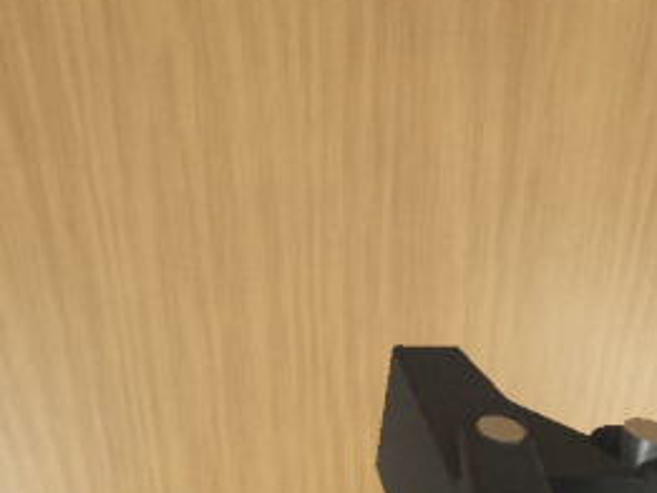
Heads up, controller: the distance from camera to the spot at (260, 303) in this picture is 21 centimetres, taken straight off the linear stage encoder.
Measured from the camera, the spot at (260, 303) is 21 centimetres away.
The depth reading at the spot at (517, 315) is 22 centimetres.
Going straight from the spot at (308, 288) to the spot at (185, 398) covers 5 centimetres.
